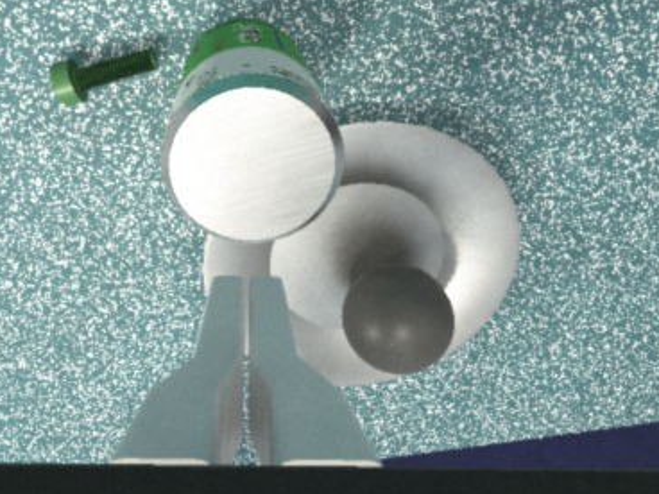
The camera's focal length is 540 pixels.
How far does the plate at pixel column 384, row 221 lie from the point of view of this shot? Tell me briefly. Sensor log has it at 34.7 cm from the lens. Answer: 34.7 cm.
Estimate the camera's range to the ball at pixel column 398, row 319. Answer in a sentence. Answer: The depth is 31.2 cm.
